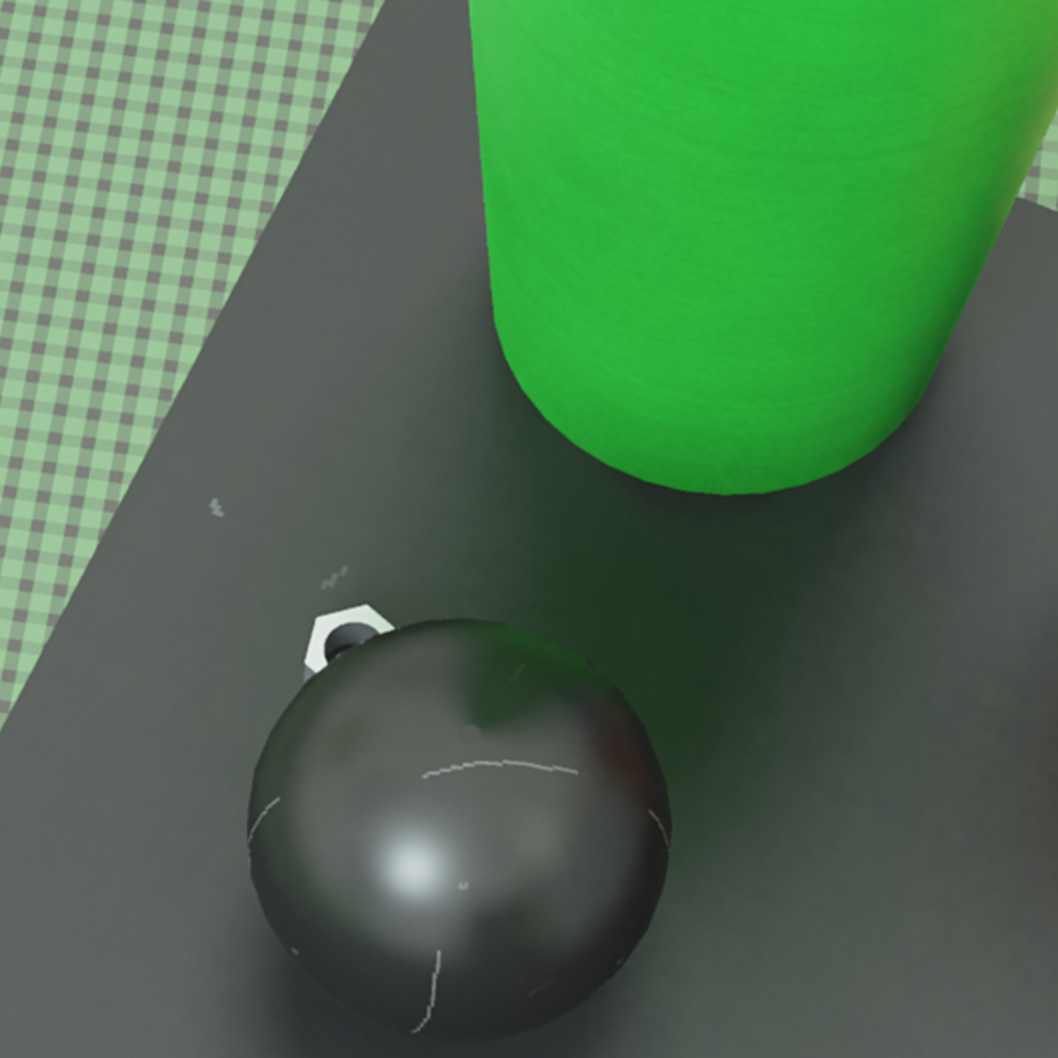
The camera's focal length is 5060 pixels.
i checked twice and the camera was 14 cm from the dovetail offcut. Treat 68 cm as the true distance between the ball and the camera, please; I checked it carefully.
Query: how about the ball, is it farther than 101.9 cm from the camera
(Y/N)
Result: N.
